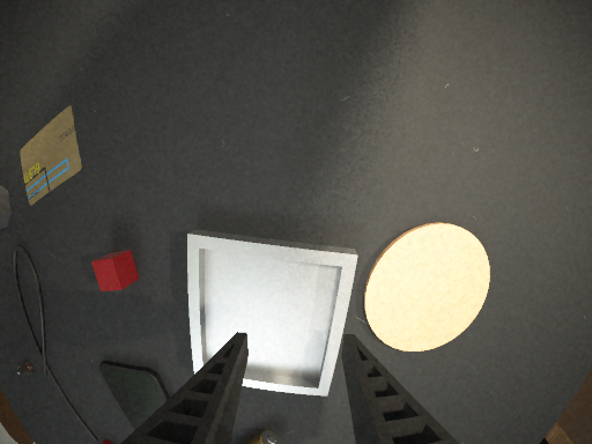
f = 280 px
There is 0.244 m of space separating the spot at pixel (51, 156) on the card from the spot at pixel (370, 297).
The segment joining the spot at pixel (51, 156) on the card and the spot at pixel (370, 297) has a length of 0.244 m.
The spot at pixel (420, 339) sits 0.152 m from the camera.
